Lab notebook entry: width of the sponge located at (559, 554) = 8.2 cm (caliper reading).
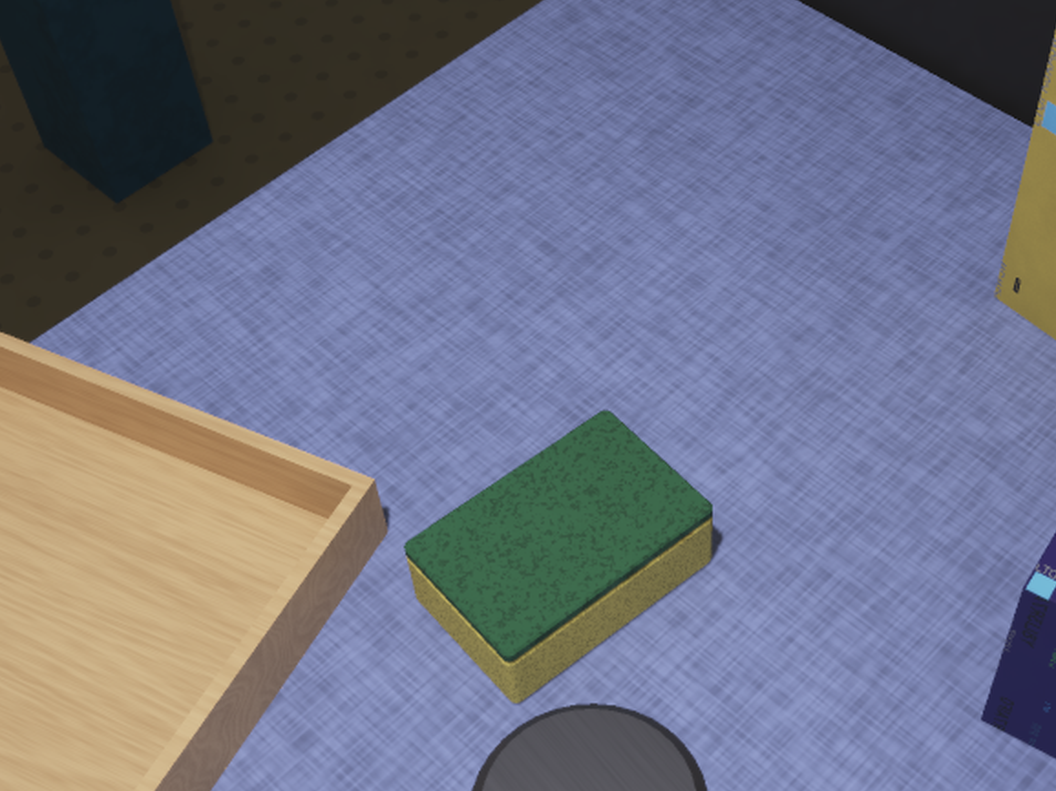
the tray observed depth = 71.7 cm
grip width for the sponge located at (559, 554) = 8.2 cm
